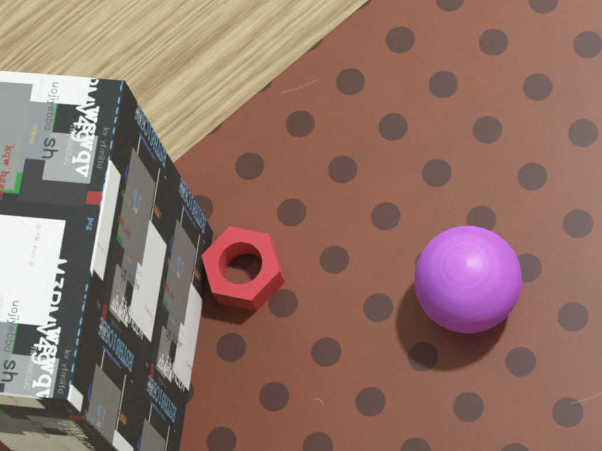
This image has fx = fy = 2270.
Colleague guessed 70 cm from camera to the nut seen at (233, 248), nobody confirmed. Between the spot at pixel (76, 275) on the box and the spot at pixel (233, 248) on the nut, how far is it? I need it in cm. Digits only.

23.1

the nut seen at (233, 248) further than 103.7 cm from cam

yes

